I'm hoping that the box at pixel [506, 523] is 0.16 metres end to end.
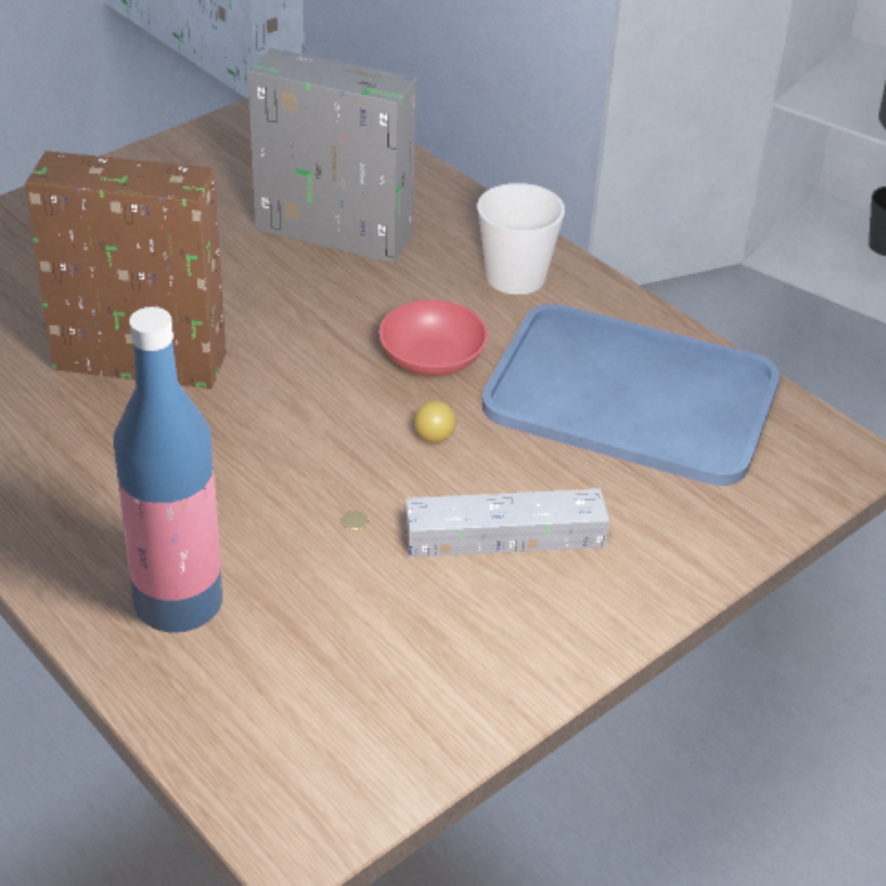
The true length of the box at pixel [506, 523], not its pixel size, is 0.17 metres.
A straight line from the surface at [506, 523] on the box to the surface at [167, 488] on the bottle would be 0.32 metres long.
